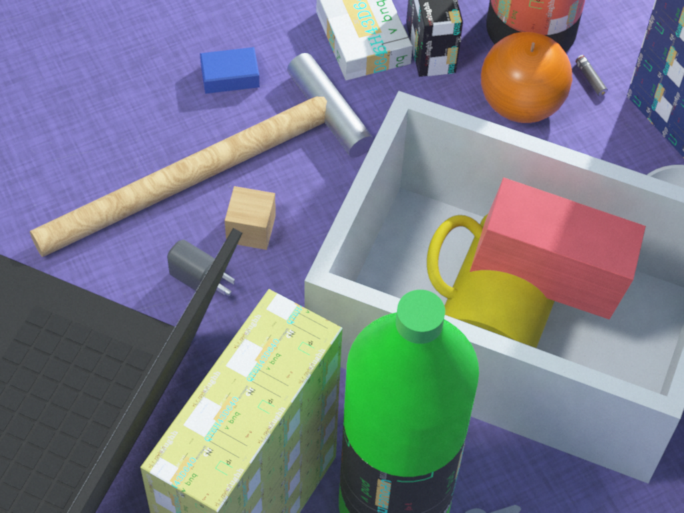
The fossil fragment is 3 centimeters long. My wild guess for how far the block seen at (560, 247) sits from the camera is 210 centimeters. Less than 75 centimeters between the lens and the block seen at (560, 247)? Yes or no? no
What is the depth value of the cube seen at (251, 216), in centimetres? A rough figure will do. 131
